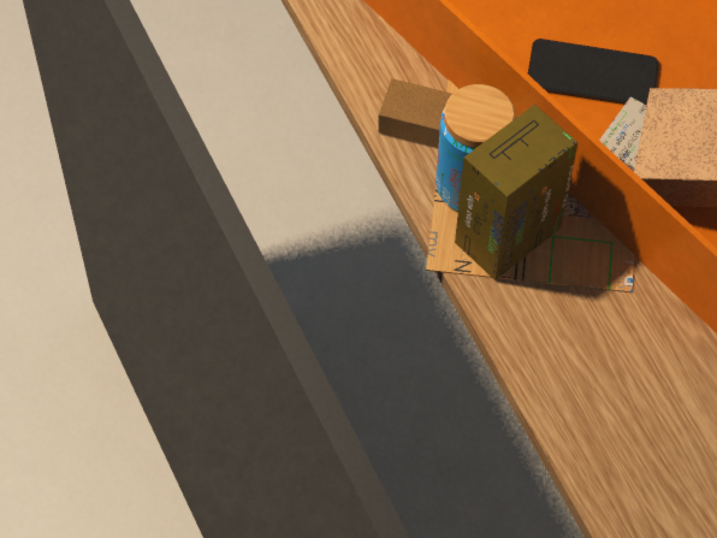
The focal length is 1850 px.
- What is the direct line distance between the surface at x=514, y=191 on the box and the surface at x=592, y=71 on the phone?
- around 0.33m
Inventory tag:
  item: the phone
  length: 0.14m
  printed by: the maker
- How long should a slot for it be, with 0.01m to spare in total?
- 0.15m
